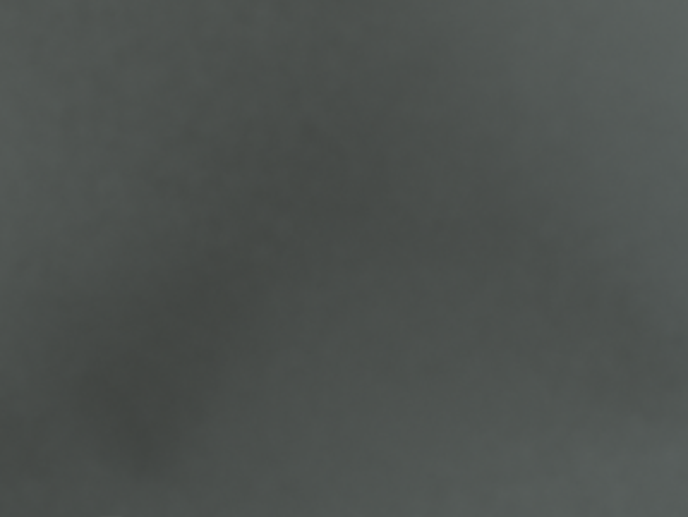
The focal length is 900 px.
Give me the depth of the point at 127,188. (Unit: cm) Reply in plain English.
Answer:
Looks like 11.2 cm.
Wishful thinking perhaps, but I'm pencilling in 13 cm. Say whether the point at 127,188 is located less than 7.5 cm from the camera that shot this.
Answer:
No
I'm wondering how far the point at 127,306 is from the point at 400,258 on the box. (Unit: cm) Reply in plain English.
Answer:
About 3.6 cm.
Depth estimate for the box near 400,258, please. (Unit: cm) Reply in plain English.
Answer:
Somewhere near 11.7 cm.
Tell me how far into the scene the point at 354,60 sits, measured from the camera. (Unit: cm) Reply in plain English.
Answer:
It's 10.5 cm away.
